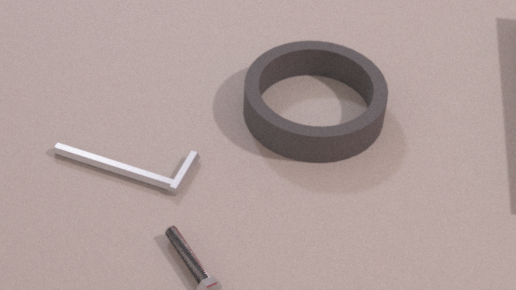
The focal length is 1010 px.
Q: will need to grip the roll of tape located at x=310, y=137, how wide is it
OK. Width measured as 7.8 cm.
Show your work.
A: Actual size = 7.8 cm (from the question)
So the width is 7.8 cm.
